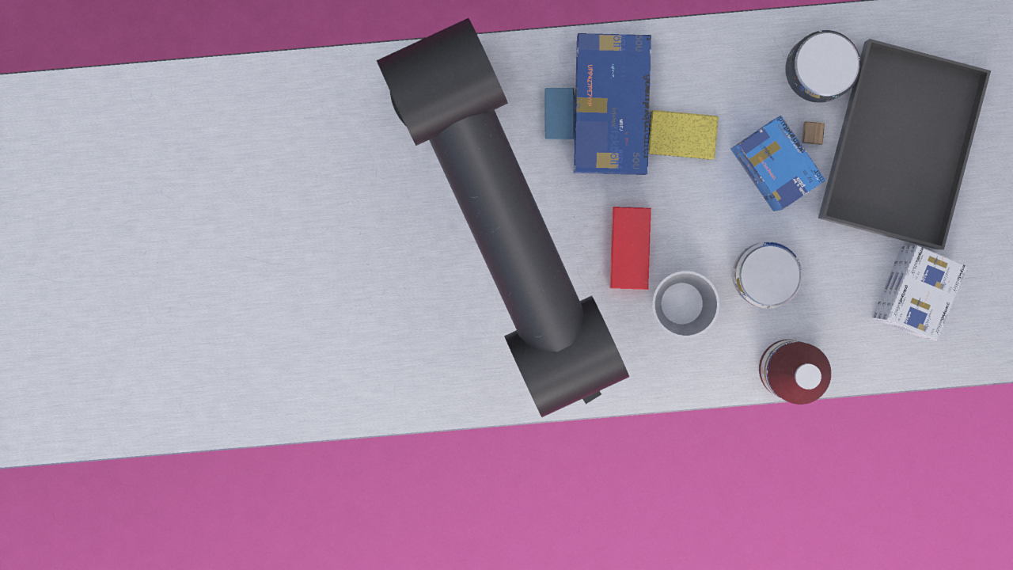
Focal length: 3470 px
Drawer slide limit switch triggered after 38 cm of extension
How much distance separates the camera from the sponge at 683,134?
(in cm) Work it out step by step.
Real span ~ 8.6 cm
Edge pixels: (649, 131), (716, 137)
Span in pixels = sqrt((716 - 649)**2 + (137 - 131)**2) = 67 px
Distance from the camera = focal length * real span / span in pixels = 3470 * 8.6 / 67 = 445.4 cm
